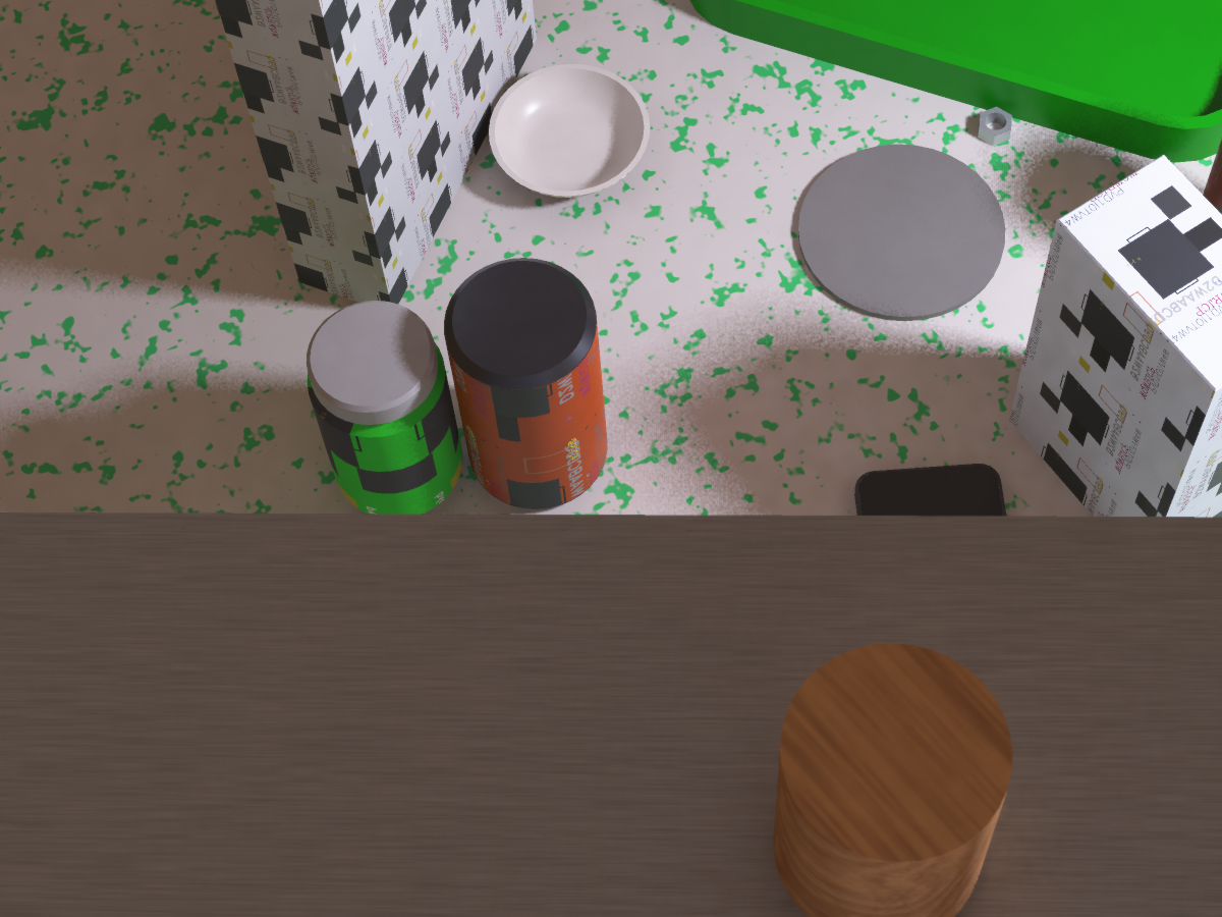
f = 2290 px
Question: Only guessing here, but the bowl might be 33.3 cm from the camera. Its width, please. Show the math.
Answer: Distance: about 115.3 cm
Endpoints: (489, 130), (649, 130)
Size in the image = 649 - 489 = 160 px
True size = distance * size in the image / focal length = 115.3 * 160 / 2290 = 8.1 cm
